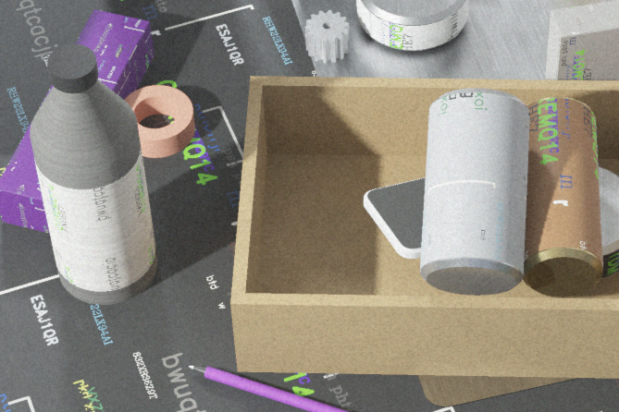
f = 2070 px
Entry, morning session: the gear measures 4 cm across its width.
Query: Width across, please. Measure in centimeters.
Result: 4
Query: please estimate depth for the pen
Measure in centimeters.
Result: 167
